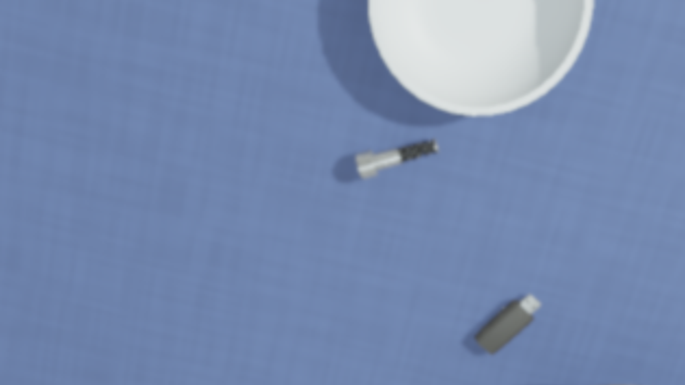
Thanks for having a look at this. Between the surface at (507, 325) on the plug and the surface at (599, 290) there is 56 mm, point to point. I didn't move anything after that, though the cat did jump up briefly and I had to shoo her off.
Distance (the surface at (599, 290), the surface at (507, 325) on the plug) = 56 mm.
